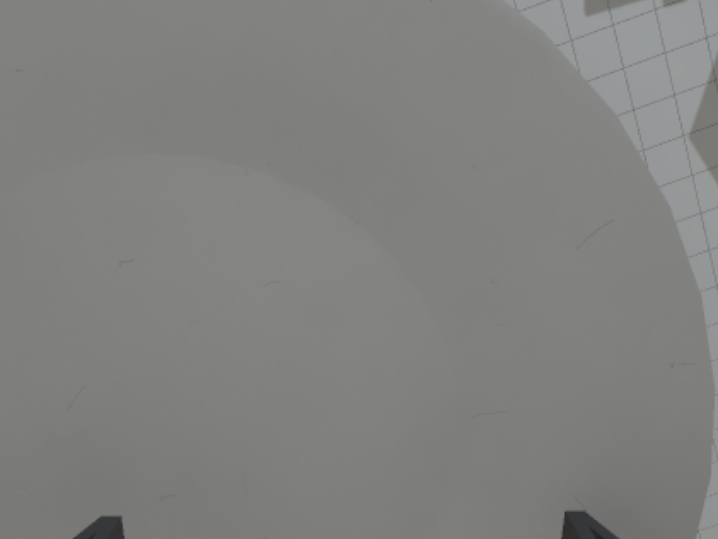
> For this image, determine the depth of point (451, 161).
0.126 meters.
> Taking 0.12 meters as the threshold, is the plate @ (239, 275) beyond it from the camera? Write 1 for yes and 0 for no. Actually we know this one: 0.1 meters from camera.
0
